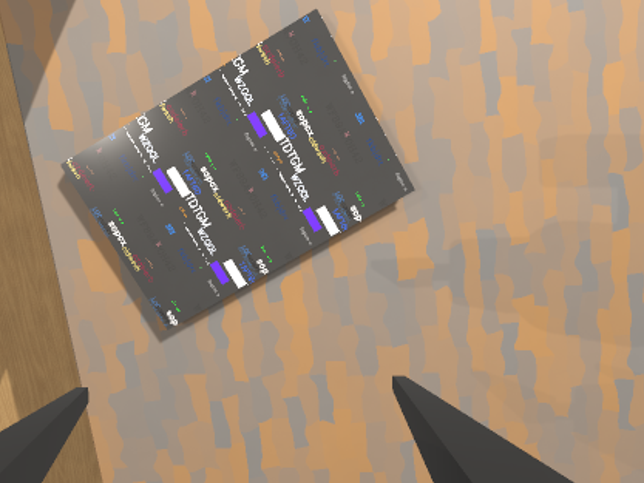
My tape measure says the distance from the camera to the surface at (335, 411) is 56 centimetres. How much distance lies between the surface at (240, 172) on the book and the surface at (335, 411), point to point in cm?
~26 centimetres
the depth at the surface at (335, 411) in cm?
56 centimetres
